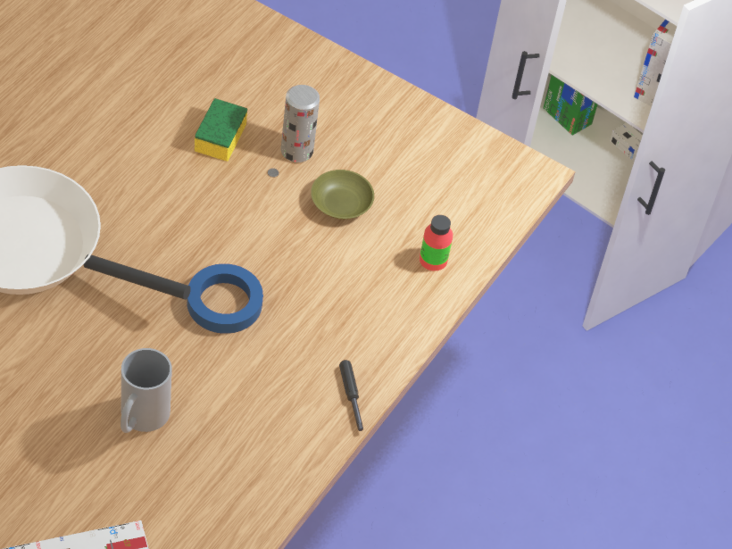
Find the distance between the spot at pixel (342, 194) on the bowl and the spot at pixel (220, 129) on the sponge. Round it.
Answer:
22 cm
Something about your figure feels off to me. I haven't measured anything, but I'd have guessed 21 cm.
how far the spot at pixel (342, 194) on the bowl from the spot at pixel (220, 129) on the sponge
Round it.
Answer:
22 cm
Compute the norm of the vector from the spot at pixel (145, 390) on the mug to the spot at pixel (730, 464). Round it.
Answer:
149 cm
